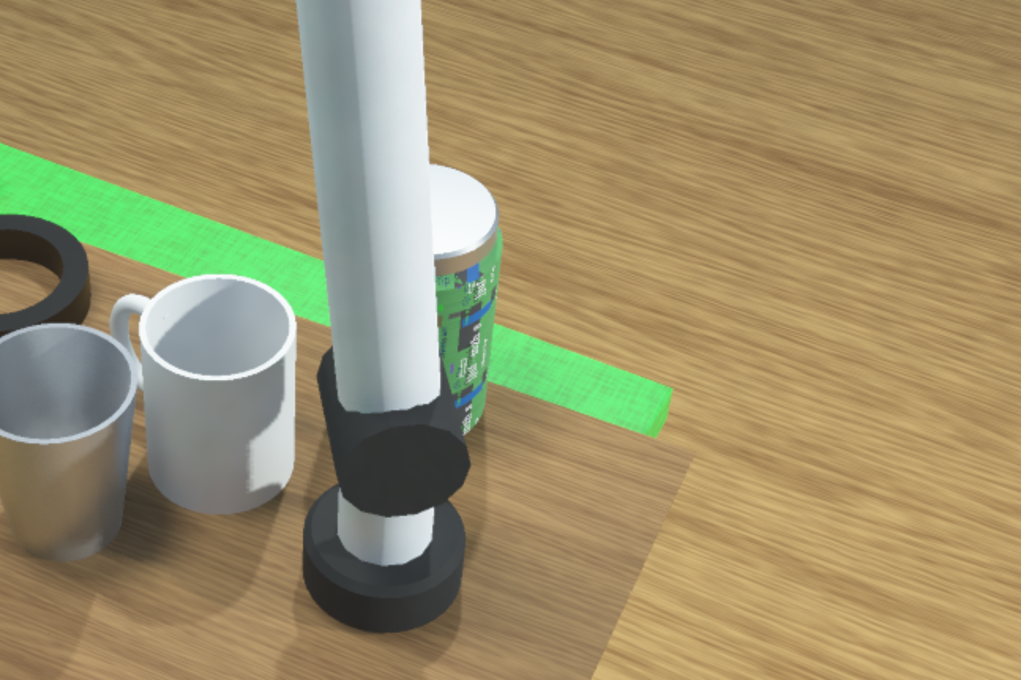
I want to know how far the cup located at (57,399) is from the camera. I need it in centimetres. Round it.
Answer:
approximately 95 centimetres
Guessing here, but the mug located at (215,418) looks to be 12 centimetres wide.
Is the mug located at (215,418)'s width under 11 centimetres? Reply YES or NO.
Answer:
YES
